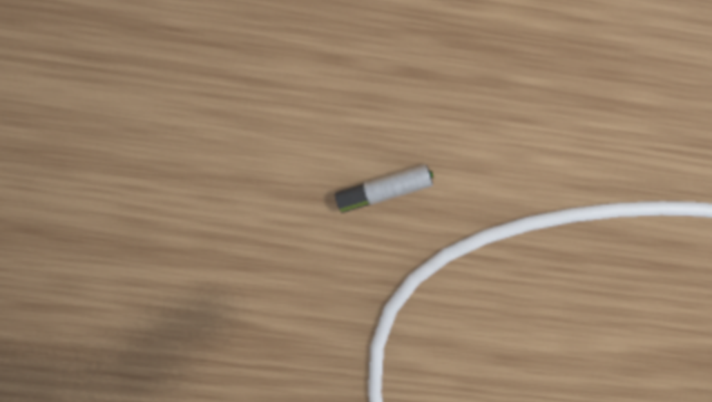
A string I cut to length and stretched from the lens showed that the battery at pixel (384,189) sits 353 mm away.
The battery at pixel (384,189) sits 353 mm from the camera.
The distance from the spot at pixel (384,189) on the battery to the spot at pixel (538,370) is 145 mm.
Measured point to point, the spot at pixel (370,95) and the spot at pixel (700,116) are 166 mm apart.
